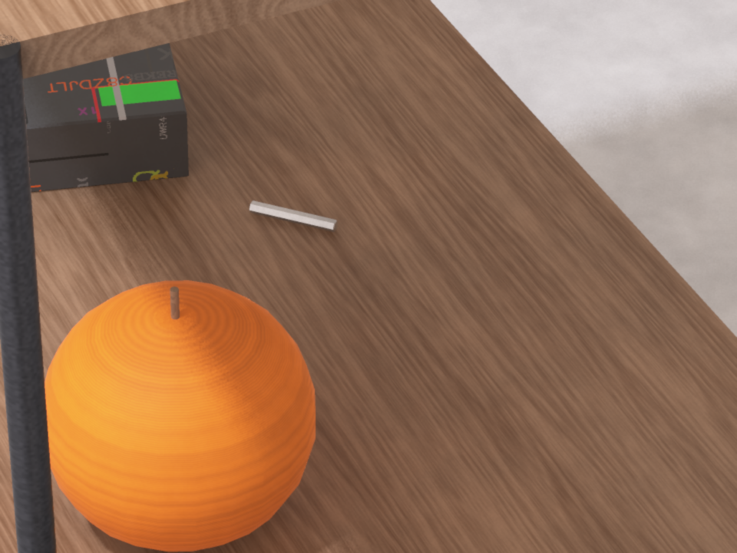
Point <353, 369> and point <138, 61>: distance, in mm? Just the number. 158
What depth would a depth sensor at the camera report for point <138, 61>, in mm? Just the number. 1027
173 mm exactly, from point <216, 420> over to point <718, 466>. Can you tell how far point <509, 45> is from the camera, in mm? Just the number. 1599
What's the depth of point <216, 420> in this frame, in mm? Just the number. 821
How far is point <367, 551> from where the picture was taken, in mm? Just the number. 869
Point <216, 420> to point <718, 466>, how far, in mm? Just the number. 173
